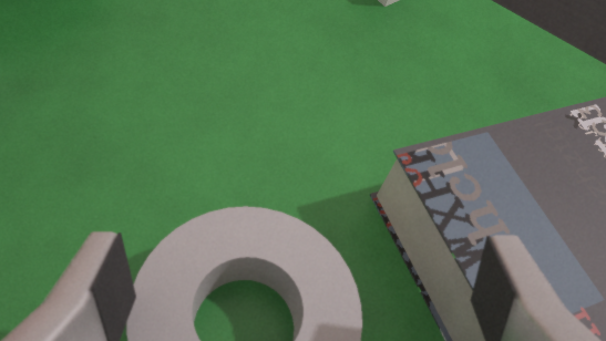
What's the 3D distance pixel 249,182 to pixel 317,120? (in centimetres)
It comes to 4.3 centimeters.

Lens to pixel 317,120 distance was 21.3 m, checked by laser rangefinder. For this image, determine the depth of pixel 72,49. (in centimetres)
It's about 21.2 centimeters away.

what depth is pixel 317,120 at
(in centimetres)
I think there's been a mix-up: it looks like 21.3 centimeters, not 21.3 m.

